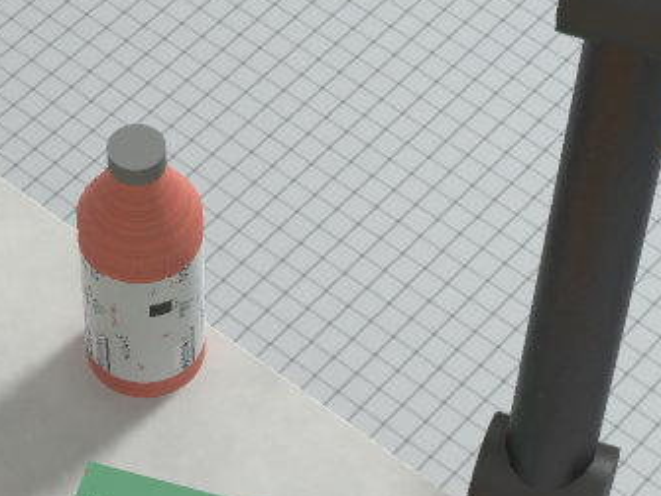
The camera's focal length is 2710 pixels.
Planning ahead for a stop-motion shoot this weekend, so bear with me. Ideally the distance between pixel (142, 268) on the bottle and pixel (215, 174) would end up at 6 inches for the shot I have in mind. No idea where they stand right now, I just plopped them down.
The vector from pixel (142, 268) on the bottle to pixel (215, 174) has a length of 51 inches.
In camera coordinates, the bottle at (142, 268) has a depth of 55 inches.
